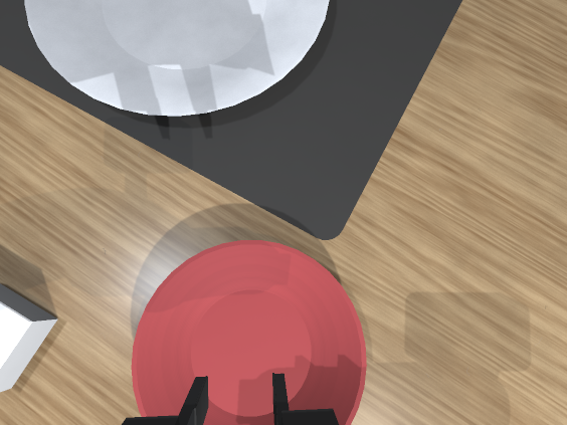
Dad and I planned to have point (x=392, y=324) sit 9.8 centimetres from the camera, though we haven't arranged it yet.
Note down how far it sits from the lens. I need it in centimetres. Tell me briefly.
The depth of point (x=392, y=324) is 24.4 centimetres.
